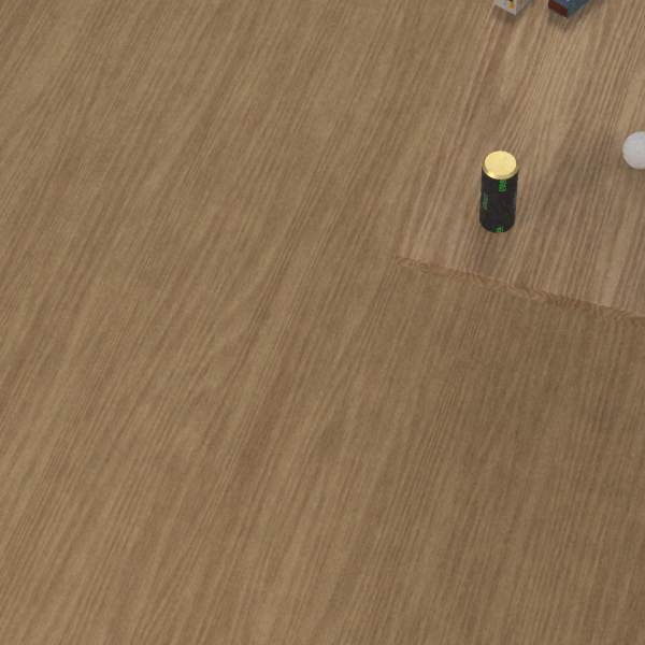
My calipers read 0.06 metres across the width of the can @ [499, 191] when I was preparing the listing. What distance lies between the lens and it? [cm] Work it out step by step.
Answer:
Actual size ≈ 6.0 cm (your figure)
Opposite edges: (480, 190), (517, 192)
Size in the image = √((517 − 480)² + (192 − 190)²) = 37 px
Focal length ≈ 2030 px
Distance = focal length × actual size / size in the image = 2030 × 6.0 / 37 = 329.2 cm
